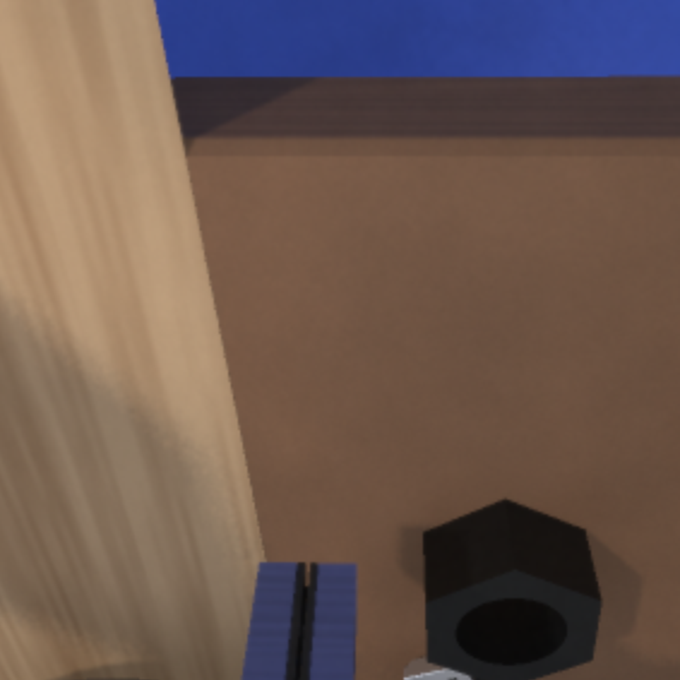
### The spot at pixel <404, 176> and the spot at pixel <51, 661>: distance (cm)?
14.9 cm

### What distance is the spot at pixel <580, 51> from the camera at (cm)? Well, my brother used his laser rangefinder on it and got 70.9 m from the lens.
It looks closer to 70.9 cm, so I'd double-check that 70.9 m.

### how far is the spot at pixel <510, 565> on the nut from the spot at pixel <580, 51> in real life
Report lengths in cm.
65 cm

